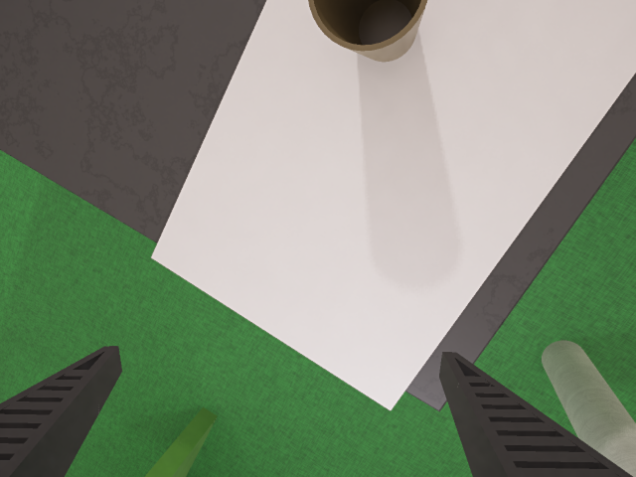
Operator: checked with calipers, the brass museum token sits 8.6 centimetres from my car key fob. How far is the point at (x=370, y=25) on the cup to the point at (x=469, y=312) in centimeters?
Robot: 23.5 centimetres
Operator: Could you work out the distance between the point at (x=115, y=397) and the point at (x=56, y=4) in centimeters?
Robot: 120.2 centimetres
